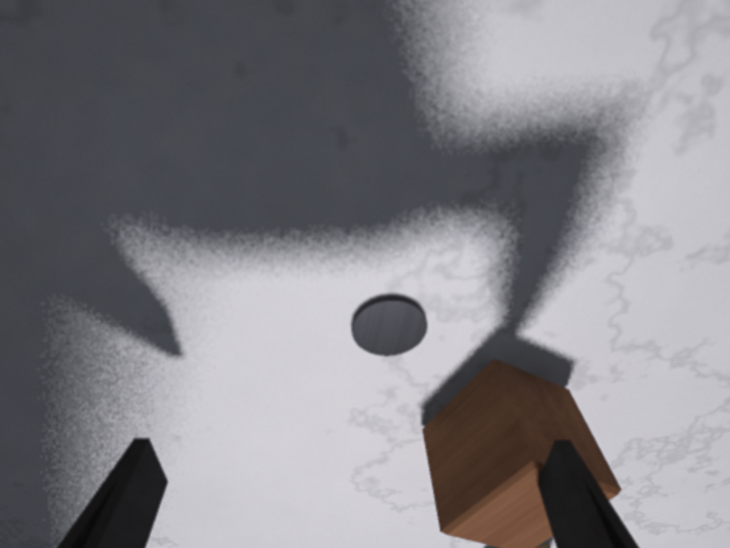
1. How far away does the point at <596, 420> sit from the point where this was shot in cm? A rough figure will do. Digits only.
16
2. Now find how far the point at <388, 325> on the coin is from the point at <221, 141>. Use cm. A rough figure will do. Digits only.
6
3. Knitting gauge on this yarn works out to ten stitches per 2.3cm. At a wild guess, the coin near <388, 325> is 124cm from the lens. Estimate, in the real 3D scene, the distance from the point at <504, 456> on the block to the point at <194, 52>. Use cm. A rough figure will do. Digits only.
11
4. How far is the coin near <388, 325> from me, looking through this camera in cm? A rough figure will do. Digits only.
12
